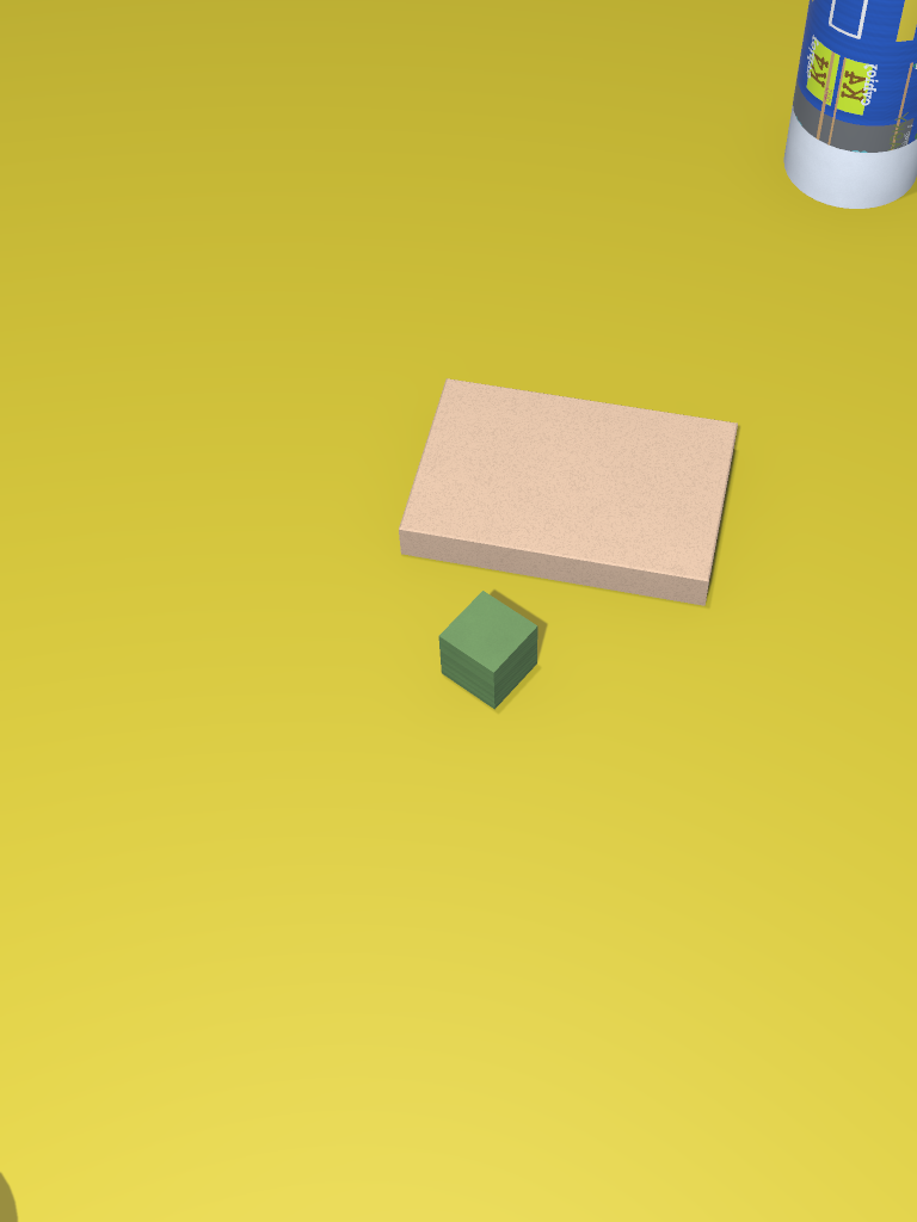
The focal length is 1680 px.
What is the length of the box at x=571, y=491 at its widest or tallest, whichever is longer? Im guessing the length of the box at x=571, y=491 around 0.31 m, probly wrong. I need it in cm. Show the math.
Depth ≈ 81.1 cm
Endpoints: (419, 463), (721, 514)
Size in the image = √((721 − 419)² + (514 − 463)²) = 306 px
True size = depth × size in the image ÷ focal length = 81.1 × 306 ÷ 1680 = 14.8 cm
